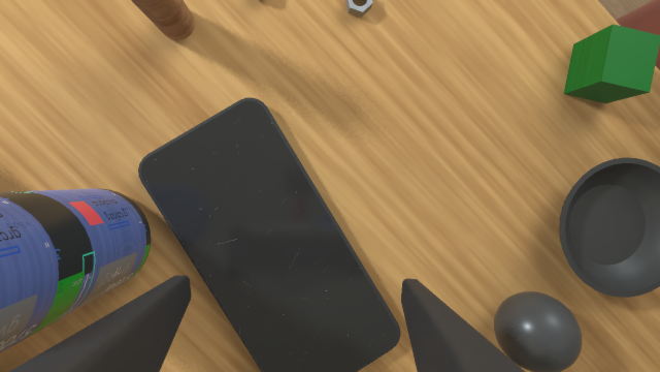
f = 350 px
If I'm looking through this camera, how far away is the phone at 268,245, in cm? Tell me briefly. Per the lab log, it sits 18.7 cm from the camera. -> 18.7 cm.
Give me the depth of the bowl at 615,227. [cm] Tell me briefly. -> 20.4 cm.
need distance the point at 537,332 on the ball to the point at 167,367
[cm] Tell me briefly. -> 19.1 cm
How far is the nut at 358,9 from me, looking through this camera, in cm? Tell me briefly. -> 19 cm from the camera.
